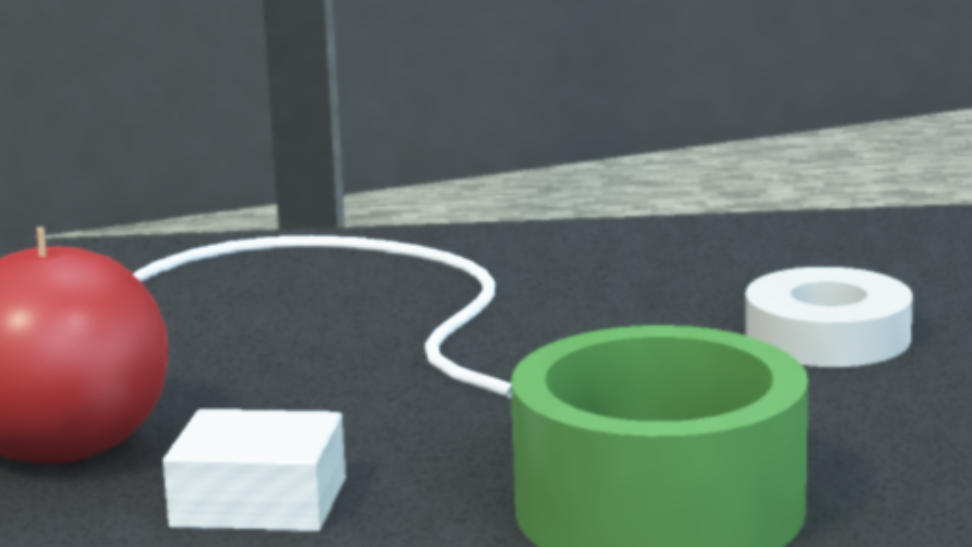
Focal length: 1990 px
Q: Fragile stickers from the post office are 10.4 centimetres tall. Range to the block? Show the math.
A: True span ≈ 6.3 cm
Endpoints: (164, 468), (344, 472)
Span in the image = sqrt((344 - 164)^2 + (472 - 468)^2) = 180 px
Depth = focal length * true span / span in the image = 1990 * 6.3 / 180 = 69.7 cm
